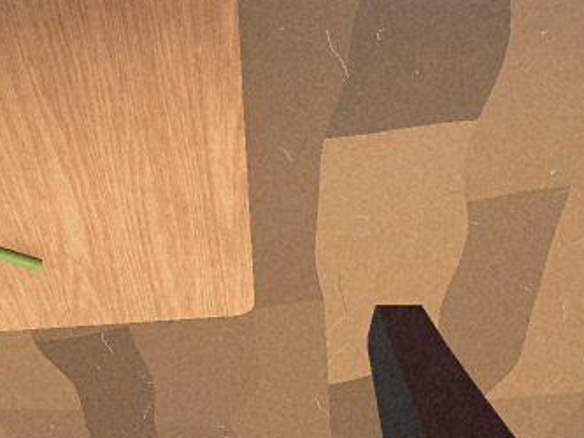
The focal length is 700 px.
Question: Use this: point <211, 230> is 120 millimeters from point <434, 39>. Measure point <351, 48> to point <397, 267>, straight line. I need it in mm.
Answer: 120 millimetres

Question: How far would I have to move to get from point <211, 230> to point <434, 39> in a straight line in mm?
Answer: It comes to 120 millimetres.

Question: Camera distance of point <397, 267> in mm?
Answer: The depth is 337 millimetres.

